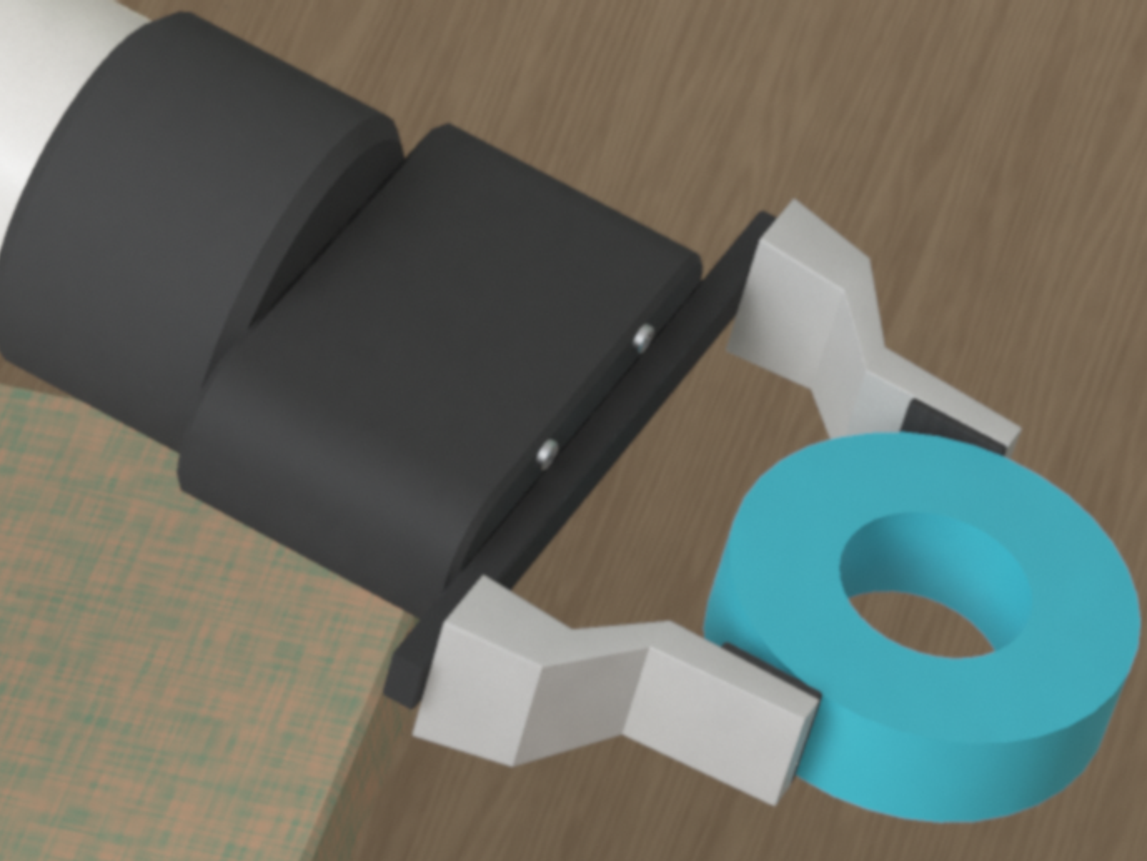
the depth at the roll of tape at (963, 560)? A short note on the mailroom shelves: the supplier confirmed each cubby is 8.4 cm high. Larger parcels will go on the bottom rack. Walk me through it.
True span ≈ 6.7 cm
Opposite edges: (723, 553), (1116, 700)
Span in the image = √((1116 − 723)² + (700 − 553)²) = 420 px
Focal length ≈ 6440 px
Distance = focal length × true span ÷ span in the image = 6440 × 6.7 ÷ 420 = 102.7 cm
